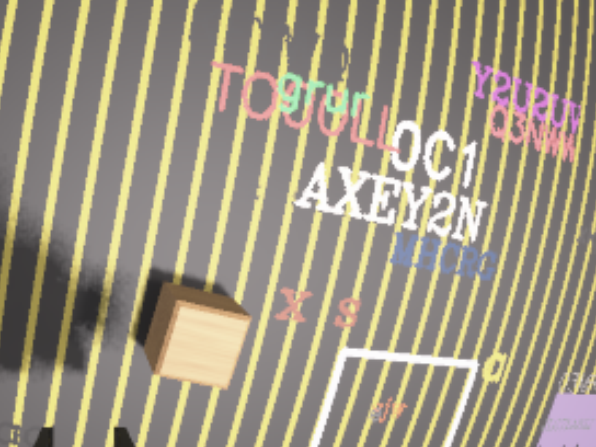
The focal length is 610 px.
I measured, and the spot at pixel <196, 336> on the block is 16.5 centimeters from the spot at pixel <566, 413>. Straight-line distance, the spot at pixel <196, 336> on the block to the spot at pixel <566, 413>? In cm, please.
16.5
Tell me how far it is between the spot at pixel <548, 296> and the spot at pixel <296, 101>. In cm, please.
11.6
